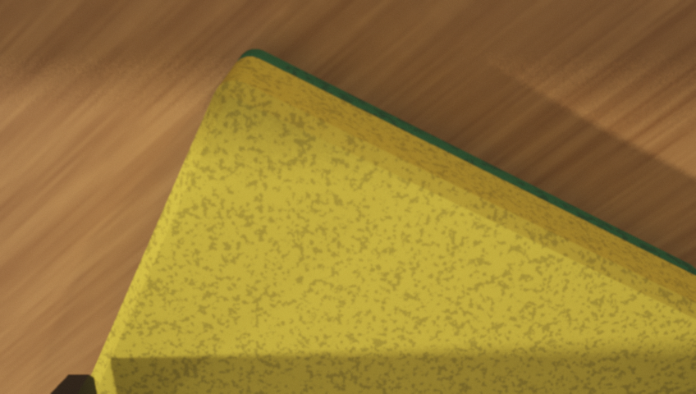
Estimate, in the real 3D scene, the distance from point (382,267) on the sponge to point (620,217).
around 0.056 m
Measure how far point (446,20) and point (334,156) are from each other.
around 0.037 m
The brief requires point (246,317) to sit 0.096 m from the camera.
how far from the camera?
around 0.105 m
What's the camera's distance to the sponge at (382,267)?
around 0.101 m
